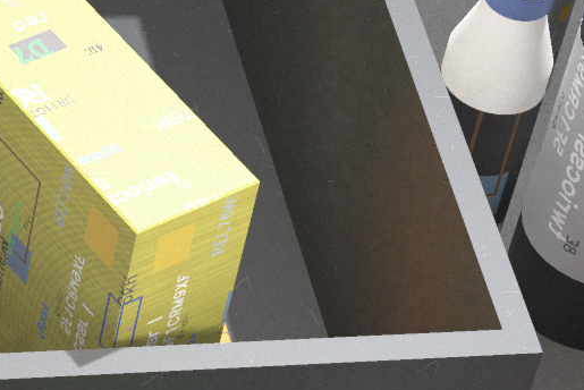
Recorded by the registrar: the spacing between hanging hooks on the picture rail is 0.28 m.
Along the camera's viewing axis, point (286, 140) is 1.7 m out.
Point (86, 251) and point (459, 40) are 0.29 m apart.
